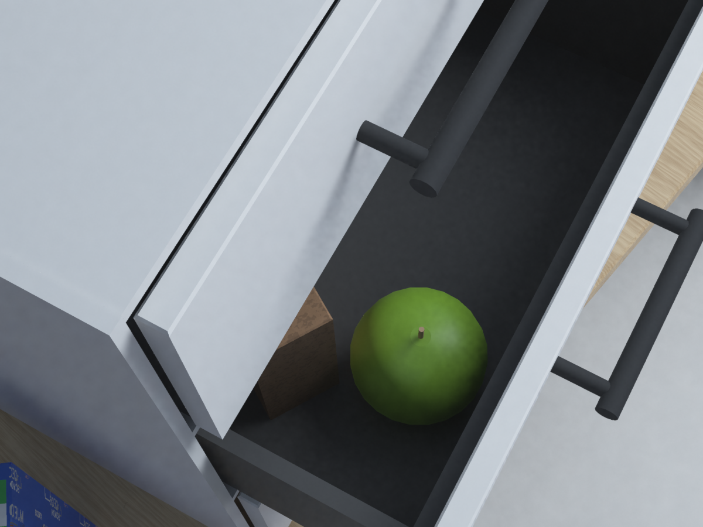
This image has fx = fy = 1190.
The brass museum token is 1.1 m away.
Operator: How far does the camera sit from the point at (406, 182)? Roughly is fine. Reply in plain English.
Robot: The depth is 0.64 m.
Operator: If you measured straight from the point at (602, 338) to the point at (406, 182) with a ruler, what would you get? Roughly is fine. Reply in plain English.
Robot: I get 1.04 m.
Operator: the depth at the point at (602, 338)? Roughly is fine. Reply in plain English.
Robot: About 1.62 m.
